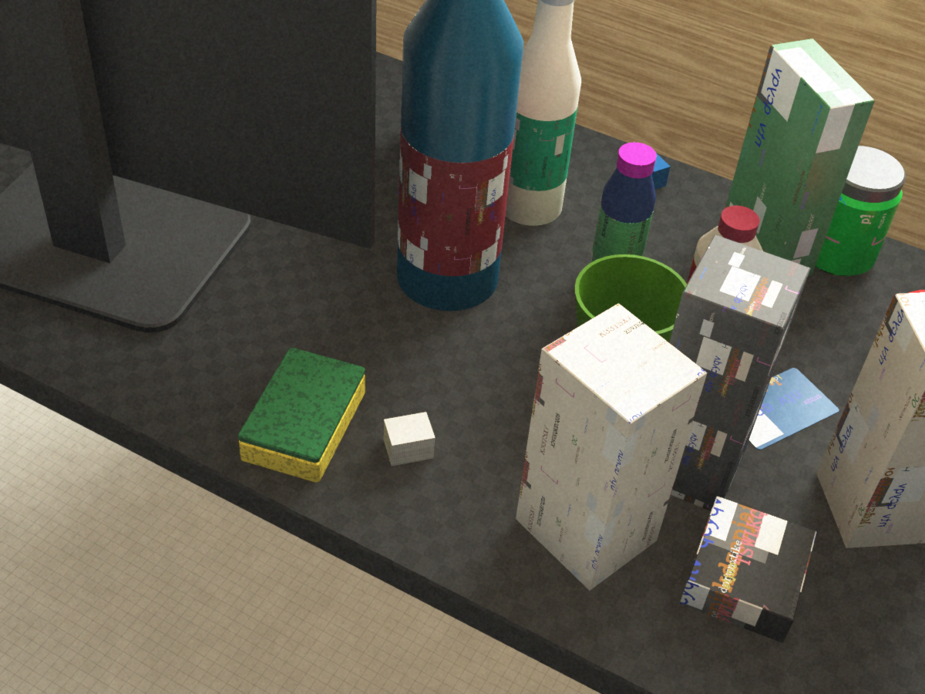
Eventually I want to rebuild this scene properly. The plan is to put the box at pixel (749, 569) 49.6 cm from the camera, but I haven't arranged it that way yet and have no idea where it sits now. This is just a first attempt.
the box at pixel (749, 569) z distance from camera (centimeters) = 81.4
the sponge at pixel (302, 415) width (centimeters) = 6.8
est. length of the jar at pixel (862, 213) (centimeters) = 11.1
